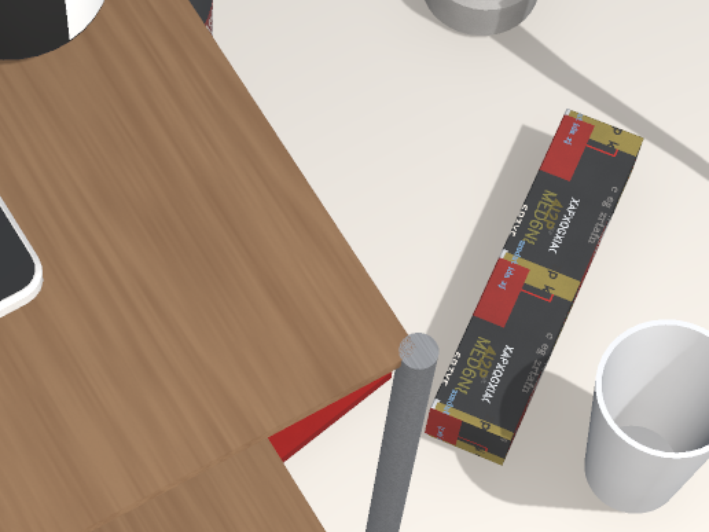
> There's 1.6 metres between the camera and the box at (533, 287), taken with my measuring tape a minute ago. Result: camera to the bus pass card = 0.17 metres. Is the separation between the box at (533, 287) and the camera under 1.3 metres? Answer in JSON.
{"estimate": false}
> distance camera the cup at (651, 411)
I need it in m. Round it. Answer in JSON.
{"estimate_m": 1.6}
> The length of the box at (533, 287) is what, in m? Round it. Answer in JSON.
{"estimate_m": 0.3}
